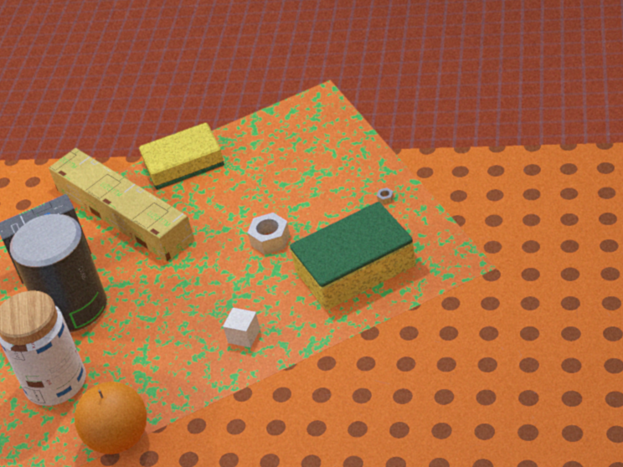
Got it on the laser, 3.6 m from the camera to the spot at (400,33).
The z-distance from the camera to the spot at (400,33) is 3.6 m.
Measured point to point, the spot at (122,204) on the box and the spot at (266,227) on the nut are 0.201 m apart.
